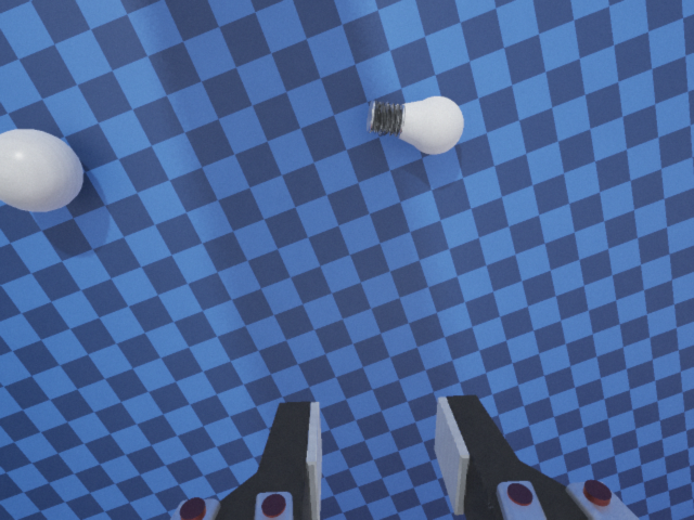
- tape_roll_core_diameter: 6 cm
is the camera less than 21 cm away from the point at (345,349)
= no
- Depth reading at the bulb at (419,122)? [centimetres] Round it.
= 20
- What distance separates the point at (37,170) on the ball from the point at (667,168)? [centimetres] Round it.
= 34
